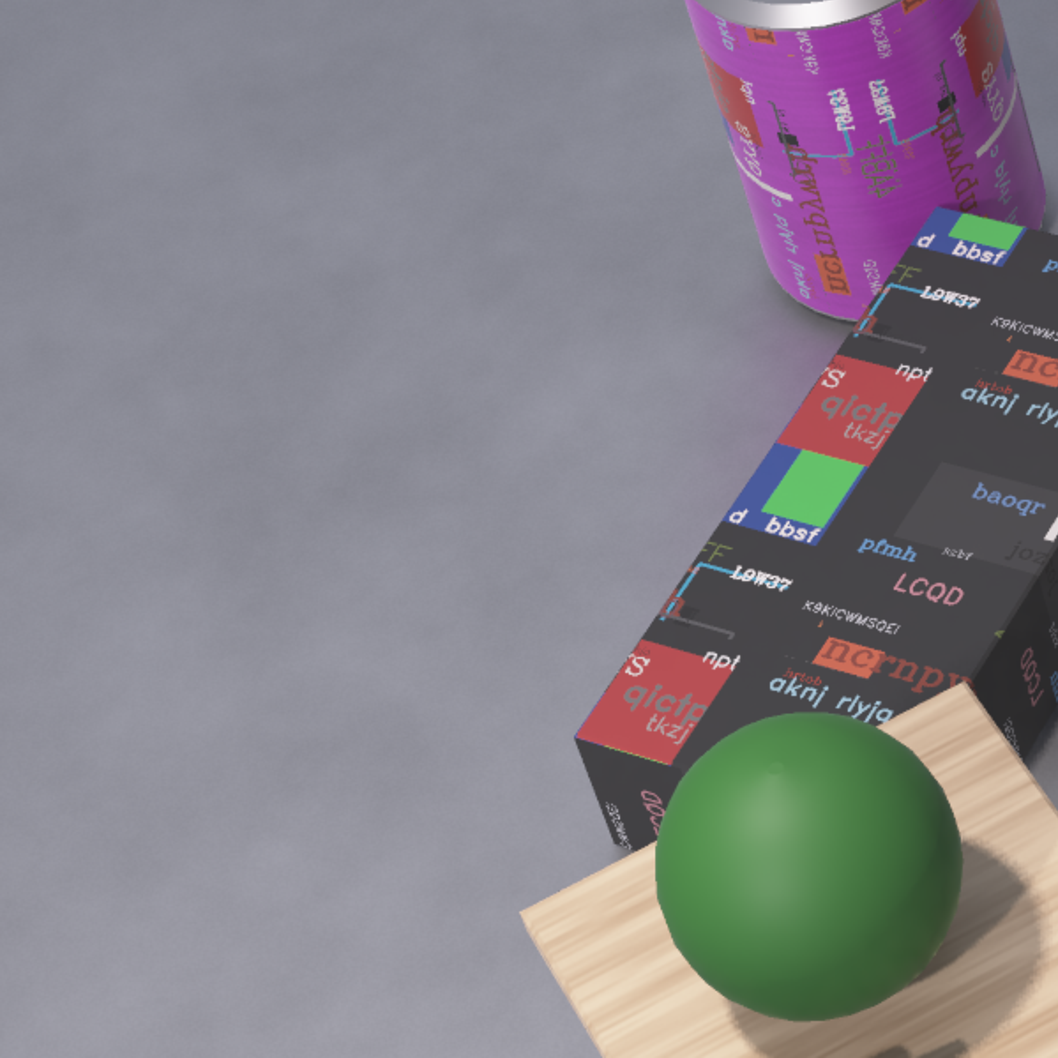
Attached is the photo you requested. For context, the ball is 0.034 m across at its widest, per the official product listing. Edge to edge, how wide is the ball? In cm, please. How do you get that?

True span ≈ 3.4 cm (as stated)
Answer: 3.4 cm
